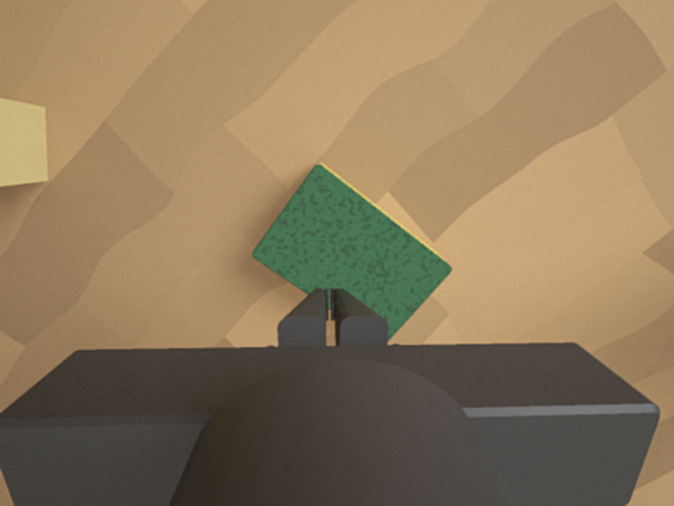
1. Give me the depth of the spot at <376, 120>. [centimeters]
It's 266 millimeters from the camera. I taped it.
26.6 cm
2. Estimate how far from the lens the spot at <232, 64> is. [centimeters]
25.3 cm
